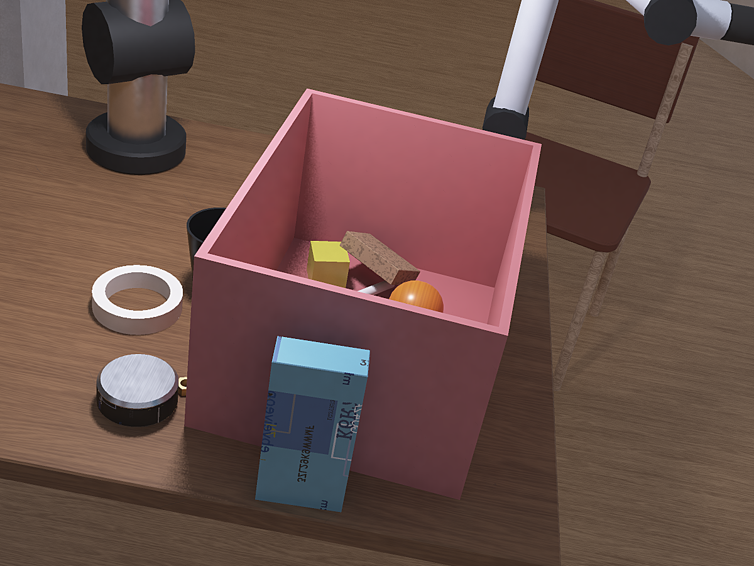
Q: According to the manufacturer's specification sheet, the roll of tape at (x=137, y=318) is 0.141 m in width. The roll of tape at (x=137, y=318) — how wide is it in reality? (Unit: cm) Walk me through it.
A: True size = 14.1 cm (as stated)
There's nothing to calculate: the width is 14.1 cm.
